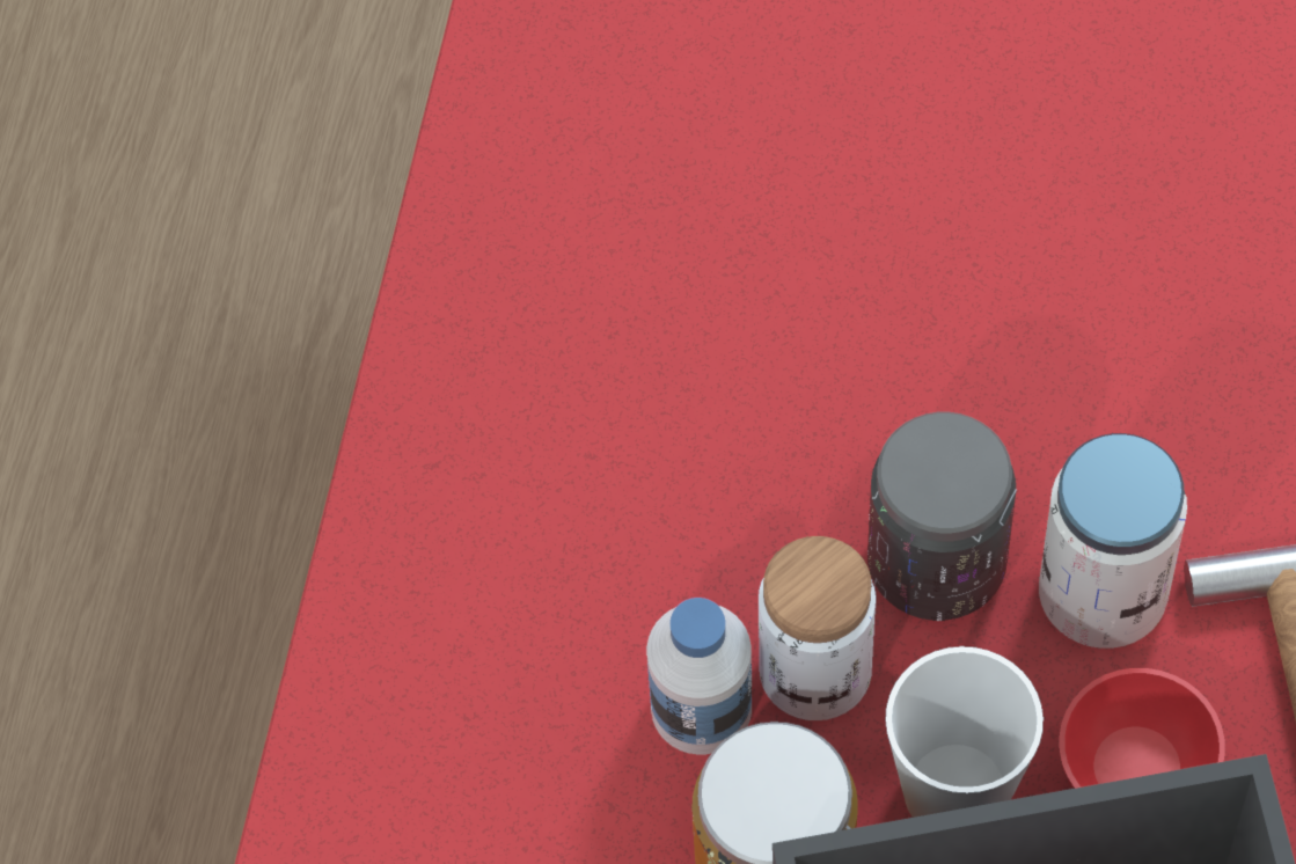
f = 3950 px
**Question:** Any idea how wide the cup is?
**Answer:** about 0.09 m

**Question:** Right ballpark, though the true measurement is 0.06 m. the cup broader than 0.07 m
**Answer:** no

